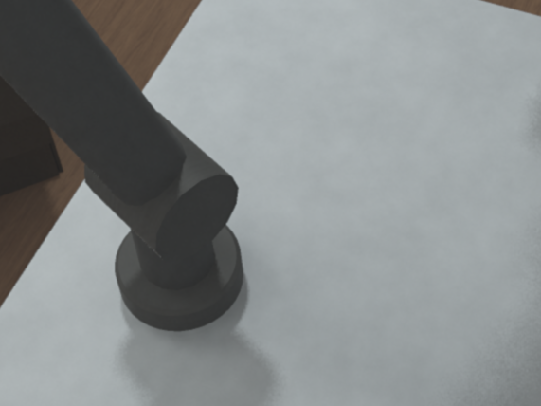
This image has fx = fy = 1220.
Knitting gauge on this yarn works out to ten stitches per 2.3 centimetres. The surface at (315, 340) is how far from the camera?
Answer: Approximately 107.1 centimetres
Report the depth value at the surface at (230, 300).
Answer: Approximately 108.4 centimetres
